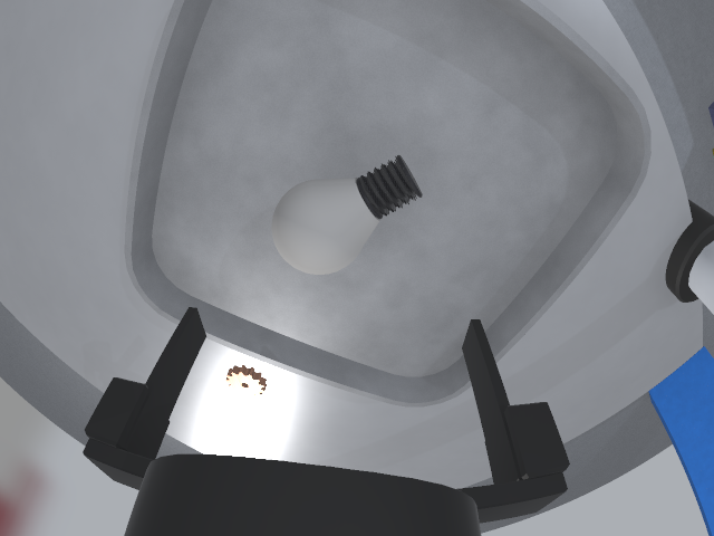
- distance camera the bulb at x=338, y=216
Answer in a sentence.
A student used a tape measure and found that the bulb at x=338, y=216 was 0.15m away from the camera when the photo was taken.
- The camera is 0.15m from the bulb at x=338, y=216.
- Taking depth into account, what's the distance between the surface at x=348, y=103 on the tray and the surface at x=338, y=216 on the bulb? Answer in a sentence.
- I get 0.064m.
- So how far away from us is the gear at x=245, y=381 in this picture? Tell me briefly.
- 0.28m.
